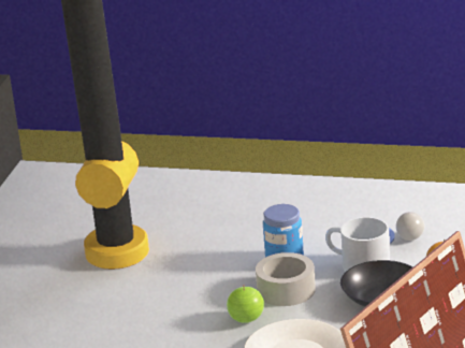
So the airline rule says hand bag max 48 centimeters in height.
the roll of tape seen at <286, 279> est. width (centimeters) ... 10
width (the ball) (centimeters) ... 5
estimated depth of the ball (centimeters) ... 317
